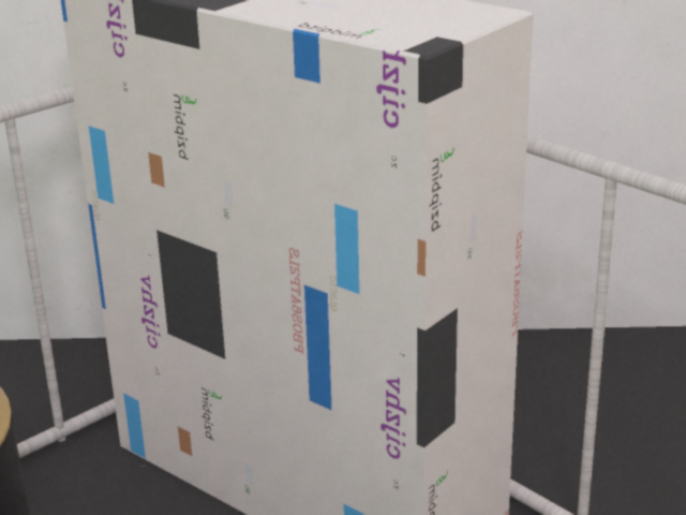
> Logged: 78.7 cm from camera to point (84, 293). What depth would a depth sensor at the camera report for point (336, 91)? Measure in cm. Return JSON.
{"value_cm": 47.7}
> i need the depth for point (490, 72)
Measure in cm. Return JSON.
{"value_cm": 48}
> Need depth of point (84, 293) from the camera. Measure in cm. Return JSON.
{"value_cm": 78.7}
